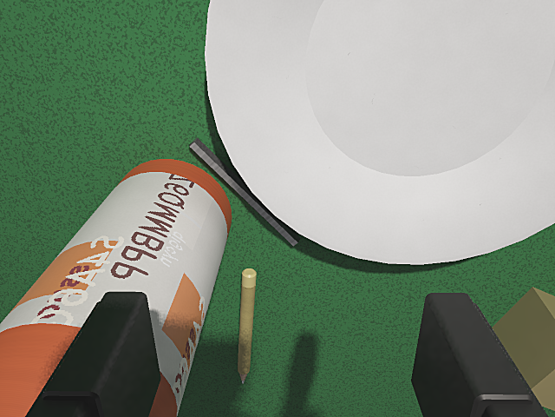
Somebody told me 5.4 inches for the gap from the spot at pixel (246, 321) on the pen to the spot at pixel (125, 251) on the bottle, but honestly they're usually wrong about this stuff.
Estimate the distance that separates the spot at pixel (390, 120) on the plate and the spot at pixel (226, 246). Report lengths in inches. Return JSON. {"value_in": 4.2}
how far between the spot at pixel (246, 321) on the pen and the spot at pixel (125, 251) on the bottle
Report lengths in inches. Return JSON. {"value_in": 4.8}
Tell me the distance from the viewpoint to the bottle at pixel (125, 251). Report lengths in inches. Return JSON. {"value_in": 5.6}
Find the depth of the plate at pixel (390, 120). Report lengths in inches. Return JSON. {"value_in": 7.4}
